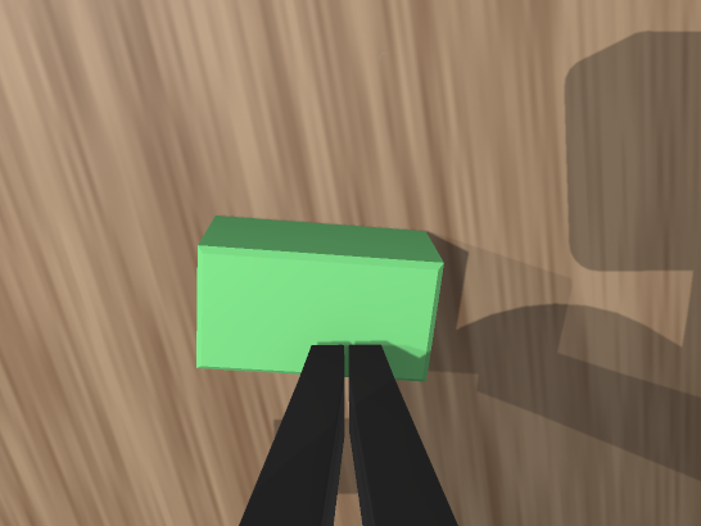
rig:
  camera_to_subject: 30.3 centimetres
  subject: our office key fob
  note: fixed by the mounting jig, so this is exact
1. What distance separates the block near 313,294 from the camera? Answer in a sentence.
The block near 313,294 has a depth from the camera of 15.3 centimetres.
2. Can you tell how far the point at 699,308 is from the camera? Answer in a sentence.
Along the camera's viewing axis, the point at 699,308 is 19.4 centimetres out.
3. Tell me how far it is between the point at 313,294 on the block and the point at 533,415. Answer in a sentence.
The segment joining the point at 313,294 on the block and the point at 533,415 has a length of 9.3 centimetres.
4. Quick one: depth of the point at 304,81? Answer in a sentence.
The range from the camera to the point at 304,81 is 16.7 centimetres.
